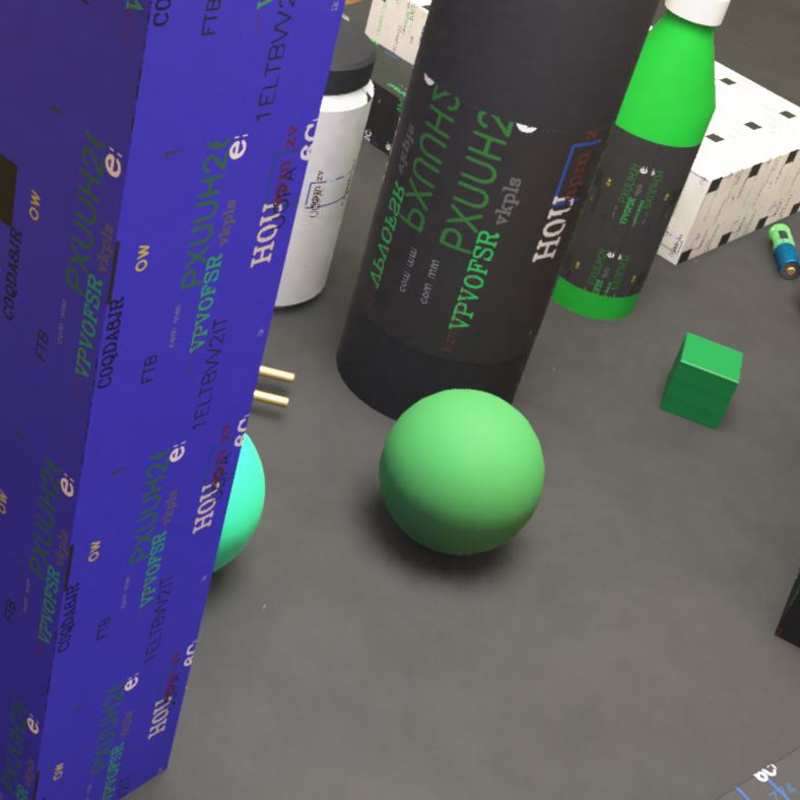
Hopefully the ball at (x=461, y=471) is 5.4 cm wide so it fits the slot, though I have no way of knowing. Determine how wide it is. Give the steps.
Depth ≈ 53.2 cm
Opposite edges: (380, 472), (543, 472)
Span in pixels = 543 − 380 = 163 px
Focal length ≈ 1360 px
Real span = depth × span in pixels / focal length = 53.2 × 163 / 1360 = 6.4 cm
